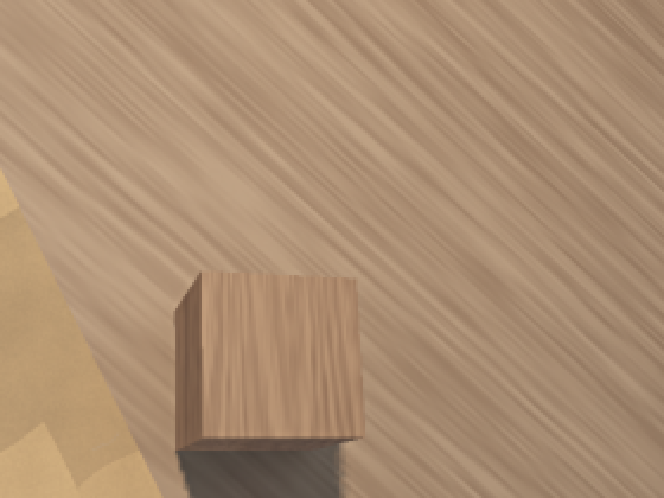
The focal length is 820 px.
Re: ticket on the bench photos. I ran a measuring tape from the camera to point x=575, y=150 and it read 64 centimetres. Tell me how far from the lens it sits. Along the camera's viewing axis, point x=575, y=150 is 64 centimetres out.
